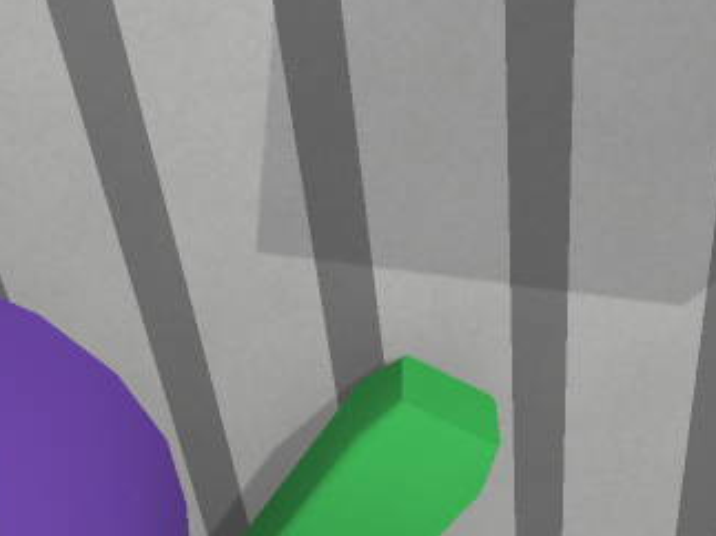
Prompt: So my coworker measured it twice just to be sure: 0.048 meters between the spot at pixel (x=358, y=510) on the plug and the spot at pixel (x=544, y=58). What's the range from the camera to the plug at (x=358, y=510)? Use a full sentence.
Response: The camera depth at the plug at (x=358, y=510) is 0.096 meters.

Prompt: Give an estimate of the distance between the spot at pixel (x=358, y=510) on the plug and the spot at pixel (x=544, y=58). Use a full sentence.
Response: From the spot at pixel (x=358, y=510) on the plug to the spot at pixel (x=544, y=58) it is 0.048 meters.

